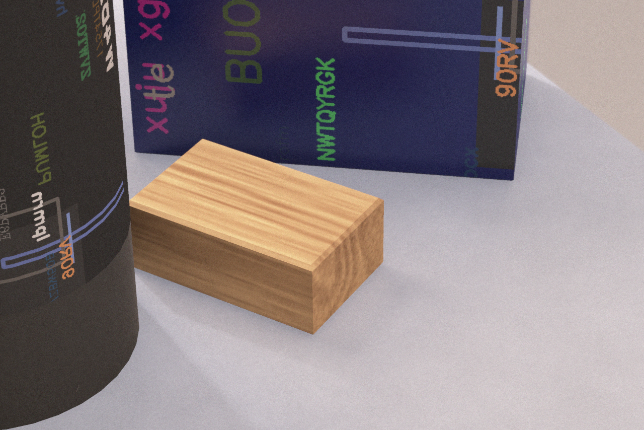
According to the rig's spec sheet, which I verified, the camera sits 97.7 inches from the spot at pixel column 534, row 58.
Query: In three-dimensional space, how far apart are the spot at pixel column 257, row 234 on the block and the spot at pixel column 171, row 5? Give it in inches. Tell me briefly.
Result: Straight line: 3.6 inches.
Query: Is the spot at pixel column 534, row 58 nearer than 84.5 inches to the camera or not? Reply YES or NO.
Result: NO
